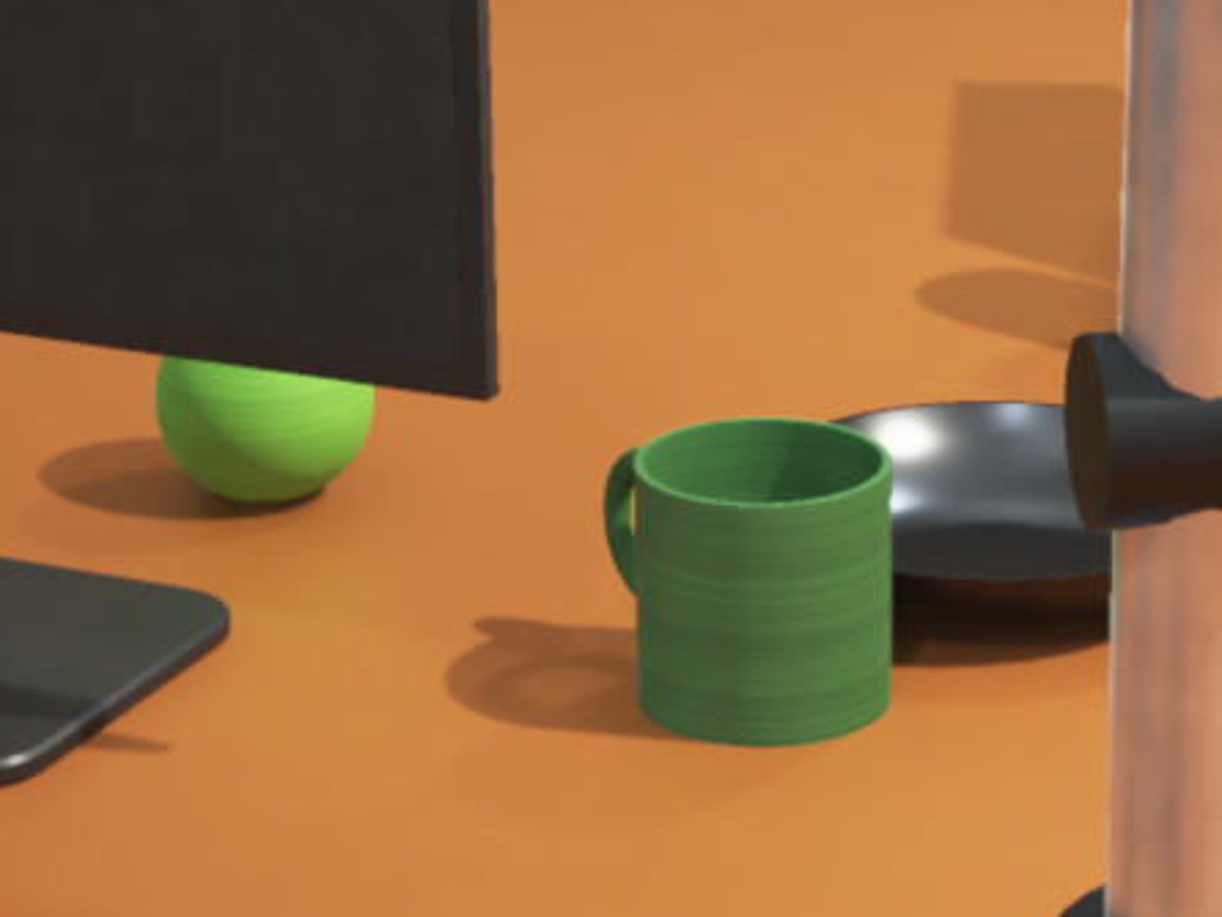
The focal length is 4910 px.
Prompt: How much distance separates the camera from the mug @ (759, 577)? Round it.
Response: 1.6 m

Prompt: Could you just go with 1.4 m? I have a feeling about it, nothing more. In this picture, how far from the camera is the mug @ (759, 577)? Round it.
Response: 1.6 m

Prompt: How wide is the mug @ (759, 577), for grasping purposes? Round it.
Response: 0.1 m

